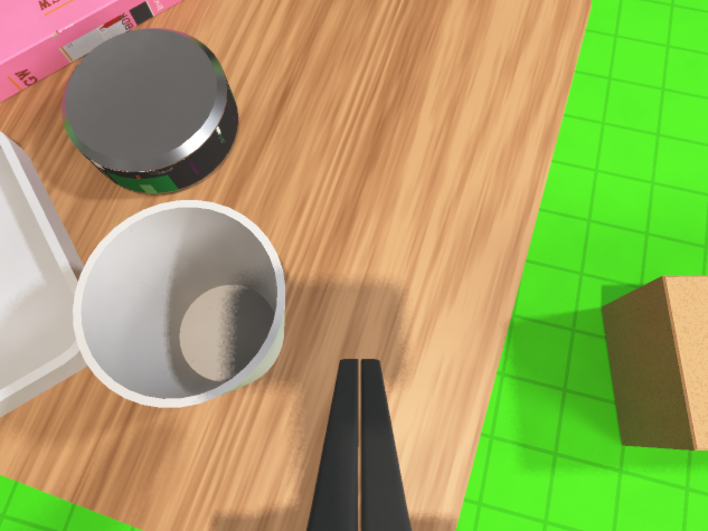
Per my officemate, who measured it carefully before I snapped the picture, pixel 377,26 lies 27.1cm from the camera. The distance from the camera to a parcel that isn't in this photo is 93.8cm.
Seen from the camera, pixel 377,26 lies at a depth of 27.1cm.
